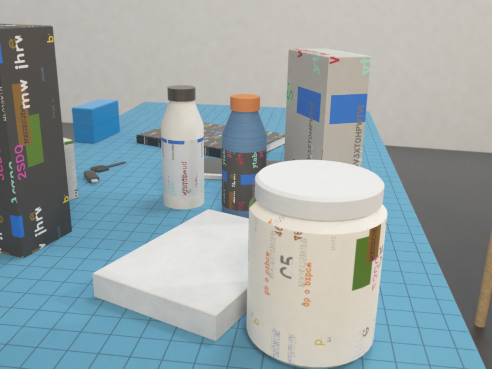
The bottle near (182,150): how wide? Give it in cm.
~4.5 cm
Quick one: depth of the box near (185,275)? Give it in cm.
~40.5 cm
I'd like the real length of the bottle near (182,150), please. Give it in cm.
~13.5 cm
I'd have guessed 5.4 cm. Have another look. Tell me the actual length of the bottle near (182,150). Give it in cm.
~13.5 cm
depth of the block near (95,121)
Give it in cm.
~85.3 cm
